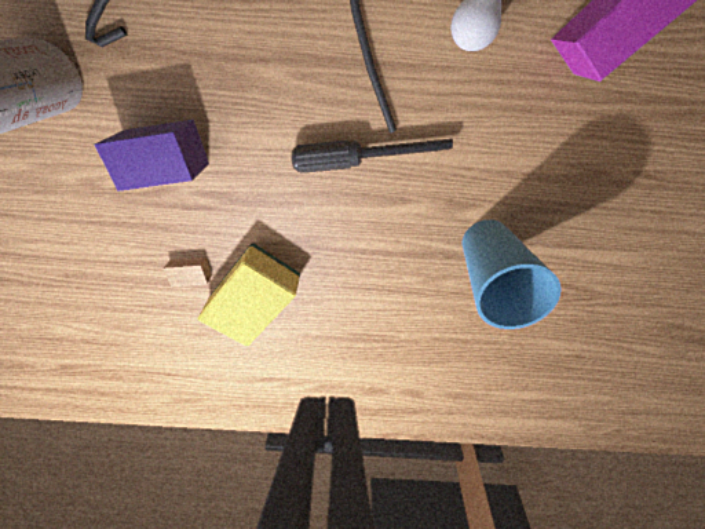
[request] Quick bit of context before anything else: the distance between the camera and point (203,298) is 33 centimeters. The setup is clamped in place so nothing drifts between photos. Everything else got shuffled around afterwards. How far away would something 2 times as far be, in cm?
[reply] 66 centimeters.
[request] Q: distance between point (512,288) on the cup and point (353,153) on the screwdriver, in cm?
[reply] About 14.4 centimeters.
